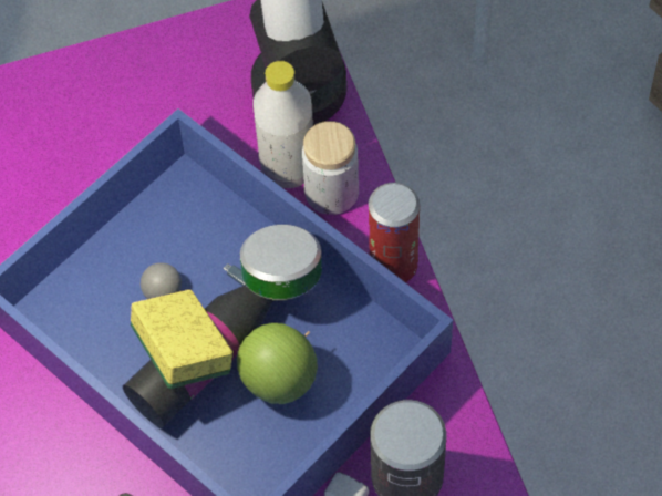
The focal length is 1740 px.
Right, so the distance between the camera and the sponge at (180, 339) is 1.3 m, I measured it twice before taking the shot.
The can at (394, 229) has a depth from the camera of 1.3 m.
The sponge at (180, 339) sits 1.3 m from the camera.
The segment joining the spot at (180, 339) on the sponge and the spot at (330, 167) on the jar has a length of 0.2 m.
